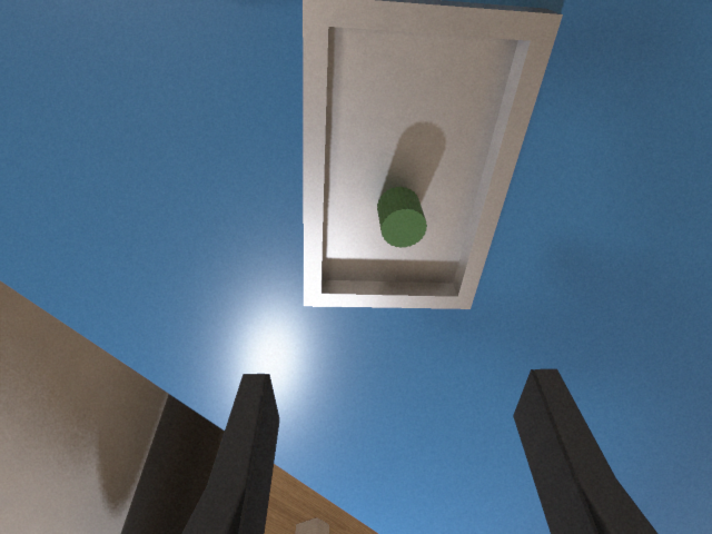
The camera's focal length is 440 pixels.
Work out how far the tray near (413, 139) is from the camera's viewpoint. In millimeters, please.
about 163 mm
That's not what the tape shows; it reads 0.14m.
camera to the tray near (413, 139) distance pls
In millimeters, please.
140 mm
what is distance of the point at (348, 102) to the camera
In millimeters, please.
about 132 mm
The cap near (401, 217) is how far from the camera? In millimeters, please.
about 140 mm
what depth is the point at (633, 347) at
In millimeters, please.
about 212 mm
